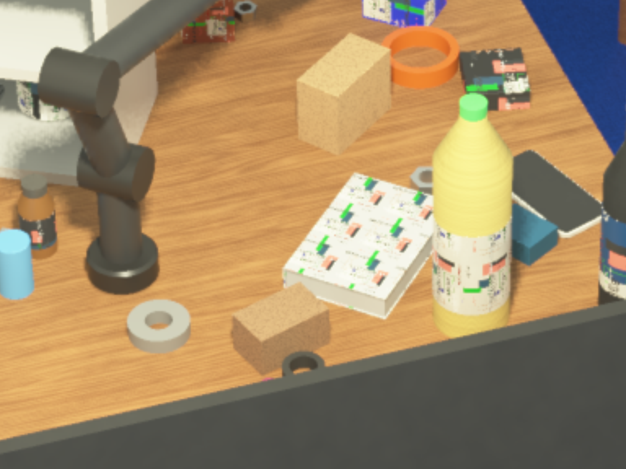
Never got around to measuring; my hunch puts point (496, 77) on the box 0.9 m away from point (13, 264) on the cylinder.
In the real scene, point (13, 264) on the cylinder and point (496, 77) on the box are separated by 0.68 m, point to point.
